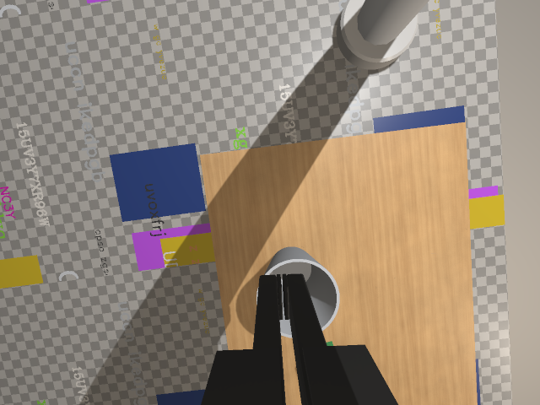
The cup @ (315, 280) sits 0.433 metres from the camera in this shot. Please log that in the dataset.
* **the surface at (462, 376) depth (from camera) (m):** 0.482
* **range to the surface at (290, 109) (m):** 0.439
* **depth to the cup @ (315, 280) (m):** 0.433
